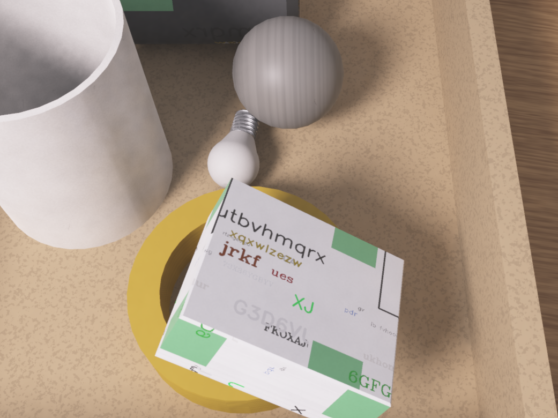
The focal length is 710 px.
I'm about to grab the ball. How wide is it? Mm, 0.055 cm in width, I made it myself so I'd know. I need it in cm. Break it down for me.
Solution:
0.055 cm can't be right, so I'll go by the picture.
Distance ~ 35.3 cm
Opposite edges: (232, 72), (343, 72)
Size in the image = 343 - 232 = 111 px
Actual size = distance * size in the image / focal length = 35.3 * 111 / 710 = 5.5 cm
